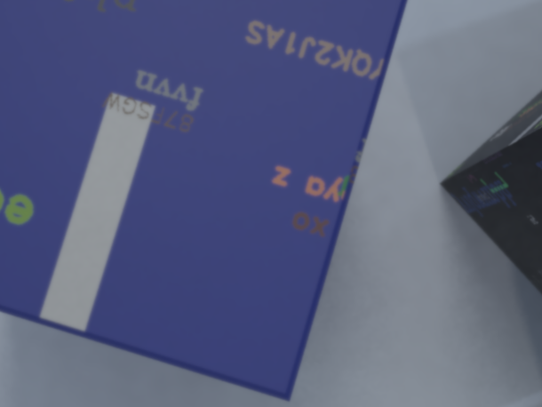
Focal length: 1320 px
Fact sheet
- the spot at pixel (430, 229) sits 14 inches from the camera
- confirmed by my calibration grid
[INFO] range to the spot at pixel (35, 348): 13.7 inches.
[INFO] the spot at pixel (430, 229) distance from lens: 14 inches.
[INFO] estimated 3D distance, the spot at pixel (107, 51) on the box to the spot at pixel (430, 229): 8.3 inches.
